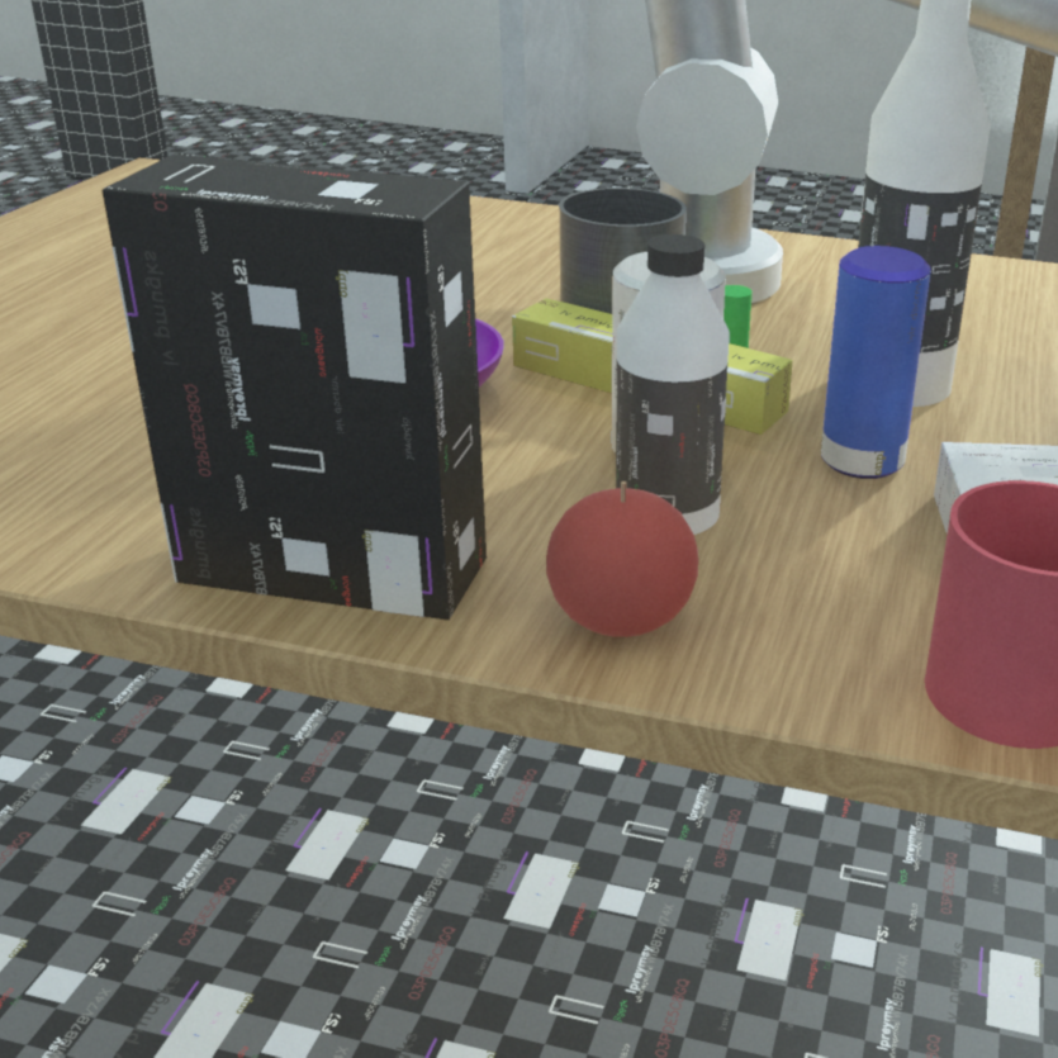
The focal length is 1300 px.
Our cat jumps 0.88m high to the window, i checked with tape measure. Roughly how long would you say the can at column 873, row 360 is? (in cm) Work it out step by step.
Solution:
Distance from the camera ≈ 77.7 cm
Edge pixels: (858, 478), (887, 248)
Apparent span = √((887 − 858)² + (478 − 248)²) = 232 px
Actual span = distance from the camera × apparent span ÷ focal length = 77.7 × 232 ÷ 1300 = 13.9 cm
